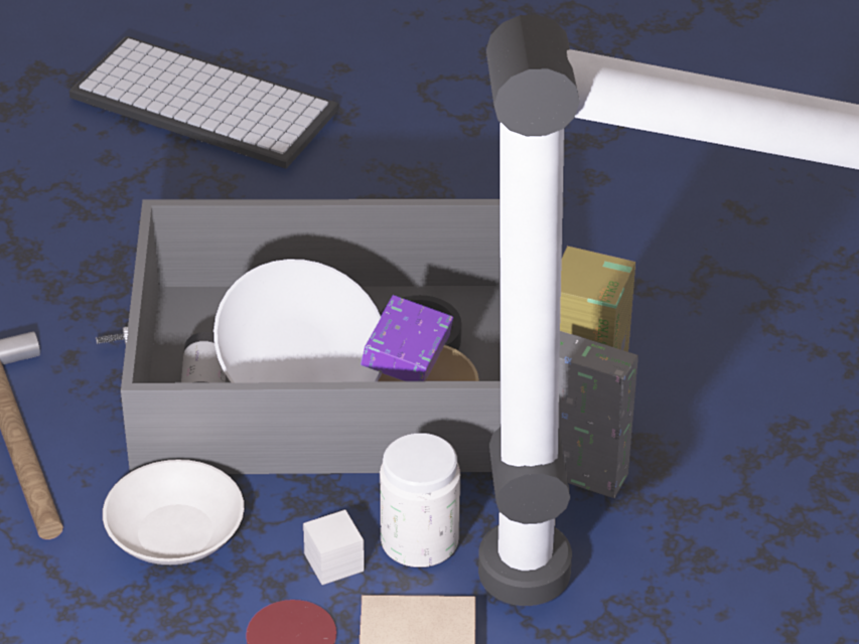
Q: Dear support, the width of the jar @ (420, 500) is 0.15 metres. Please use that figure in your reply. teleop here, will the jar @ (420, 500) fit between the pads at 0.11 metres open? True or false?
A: false
